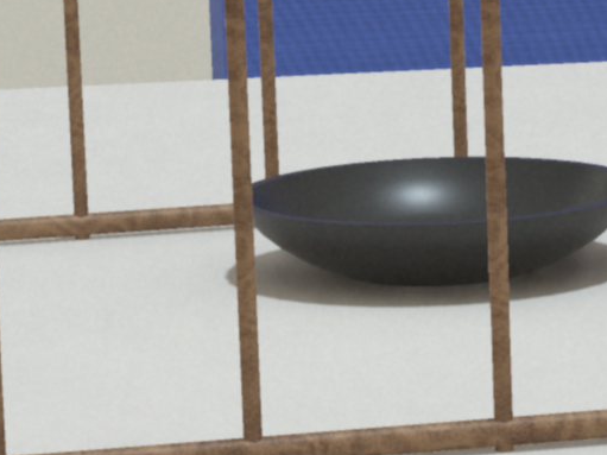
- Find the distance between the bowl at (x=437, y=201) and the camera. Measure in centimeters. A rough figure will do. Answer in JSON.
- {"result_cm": 103}
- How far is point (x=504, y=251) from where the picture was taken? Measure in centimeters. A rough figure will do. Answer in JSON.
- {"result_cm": 80}
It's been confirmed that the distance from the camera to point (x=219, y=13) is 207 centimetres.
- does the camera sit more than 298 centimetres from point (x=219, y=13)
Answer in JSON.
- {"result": false}
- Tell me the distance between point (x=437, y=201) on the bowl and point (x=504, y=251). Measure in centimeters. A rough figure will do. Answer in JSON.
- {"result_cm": 25}
